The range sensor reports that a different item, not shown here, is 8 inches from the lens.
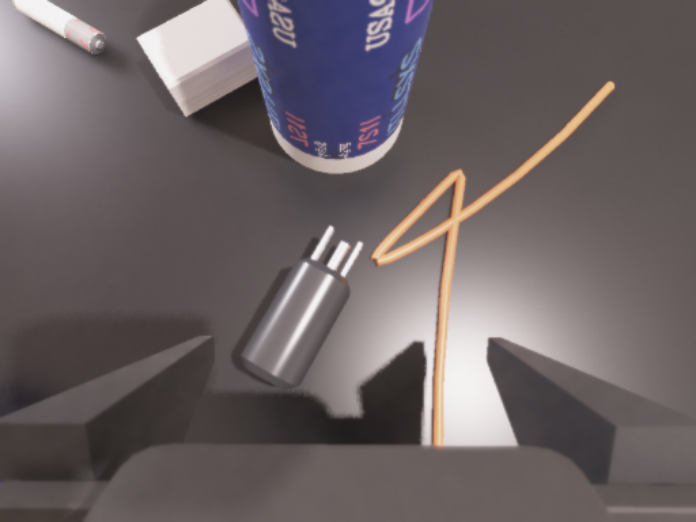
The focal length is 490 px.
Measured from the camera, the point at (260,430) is 7.7 inches away.
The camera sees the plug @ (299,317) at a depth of 6.8 inches.
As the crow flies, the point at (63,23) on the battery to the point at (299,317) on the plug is 6.9 inches.
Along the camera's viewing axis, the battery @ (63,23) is 8.8 inches out.
